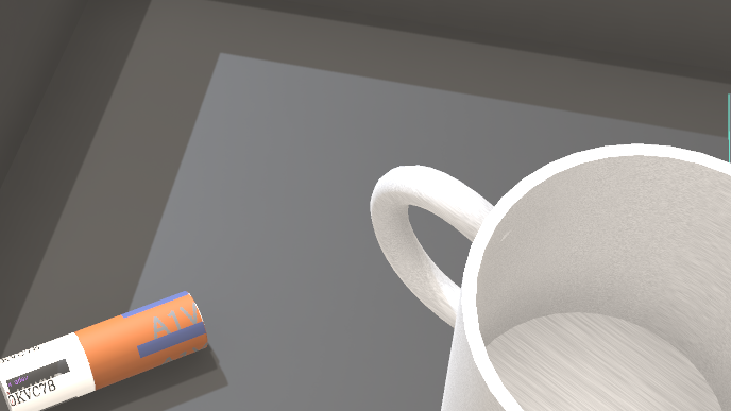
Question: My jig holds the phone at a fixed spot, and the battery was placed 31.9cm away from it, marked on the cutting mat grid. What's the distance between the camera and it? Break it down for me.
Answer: Depth ≈ 31.9 cm (given)
No estimate is needed, so the answer is 31.9 cm.
